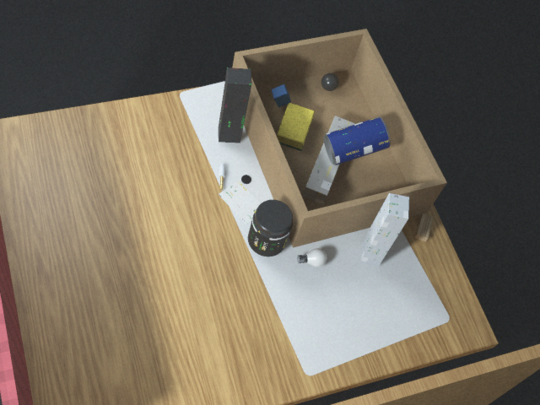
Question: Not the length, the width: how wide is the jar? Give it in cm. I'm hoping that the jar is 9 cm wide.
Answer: 7 cm

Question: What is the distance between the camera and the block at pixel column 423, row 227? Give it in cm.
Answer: 155 cm

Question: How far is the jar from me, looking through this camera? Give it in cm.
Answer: 140 cm

